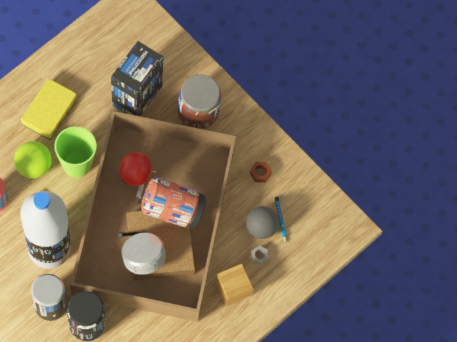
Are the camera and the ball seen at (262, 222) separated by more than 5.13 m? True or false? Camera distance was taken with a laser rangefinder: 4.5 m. False
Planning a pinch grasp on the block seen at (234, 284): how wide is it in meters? 0.09
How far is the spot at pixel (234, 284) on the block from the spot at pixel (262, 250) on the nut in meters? 0.16
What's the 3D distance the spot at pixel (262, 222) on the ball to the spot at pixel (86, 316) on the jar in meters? 0.58
